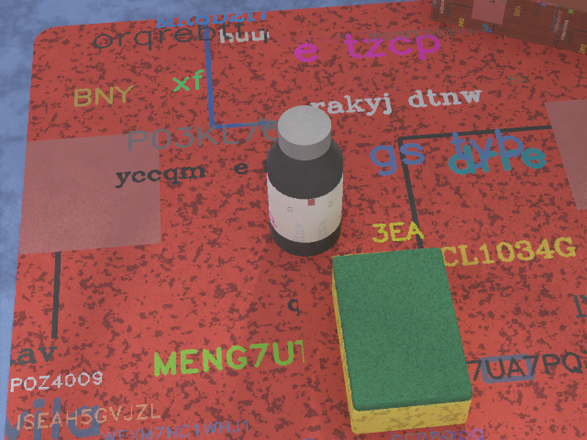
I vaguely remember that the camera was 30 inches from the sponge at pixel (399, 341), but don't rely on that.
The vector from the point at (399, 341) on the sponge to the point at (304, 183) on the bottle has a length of 4.1 inches.
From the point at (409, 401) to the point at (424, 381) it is 0.6 inches.
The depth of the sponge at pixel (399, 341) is 24.1 inches.
